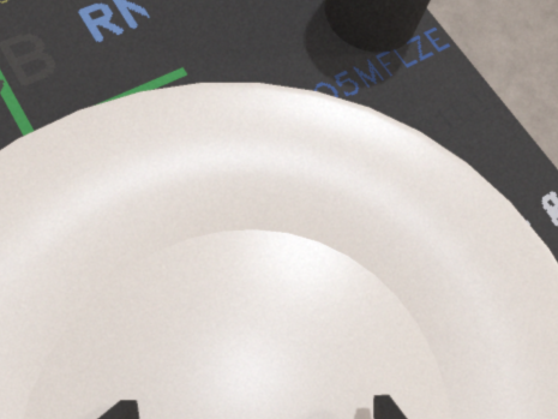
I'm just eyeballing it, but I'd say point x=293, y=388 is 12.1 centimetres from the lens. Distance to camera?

Roughly 13.5 centimetres.

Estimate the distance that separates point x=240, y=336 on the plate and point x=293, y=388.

Roughly 2.4 centimetres.

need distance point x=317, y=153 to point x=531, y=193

Roughly 9.2 centimetres.

